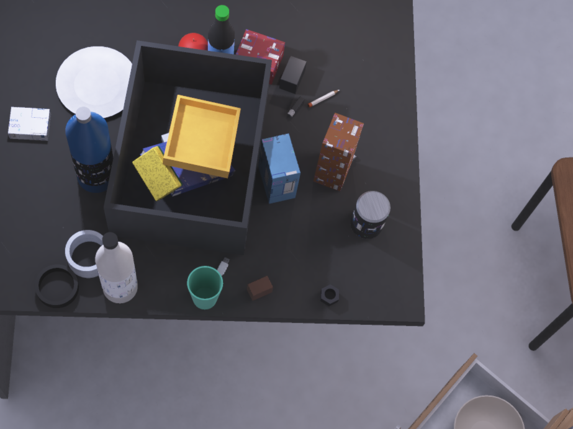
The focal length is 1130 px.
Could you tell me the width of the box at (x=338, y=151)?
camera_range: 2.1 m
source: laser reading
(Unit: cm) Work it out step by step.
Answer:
Distance ≈ 210.0 cm (from the question)
Edges: (322, 146), (353, 157)
Size in the image = √((353 - 322)² + (157 - 146)²) = 33 px
Real size = distance · size in the image / focal length = 210.0 · 33 / 1130 = 6.1 cm
